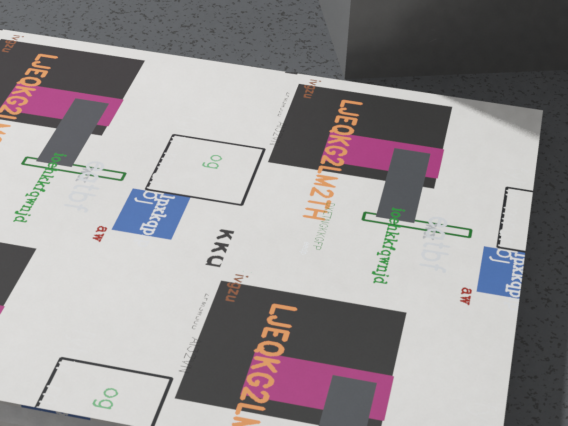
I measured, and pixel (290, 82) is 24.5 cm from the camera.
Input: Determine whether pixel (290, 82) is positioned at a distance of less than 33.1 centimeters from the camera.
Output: yes
